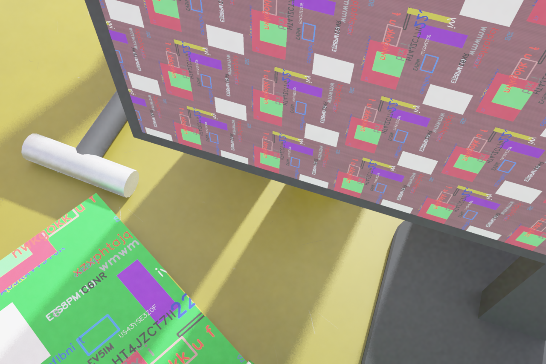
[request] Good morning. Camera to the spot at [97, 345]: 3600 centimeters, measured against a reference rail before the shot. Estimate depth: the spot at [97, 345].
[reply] I think there's been a mix-up: it looks like 42.8 centimeters, not 3600 centimeters.
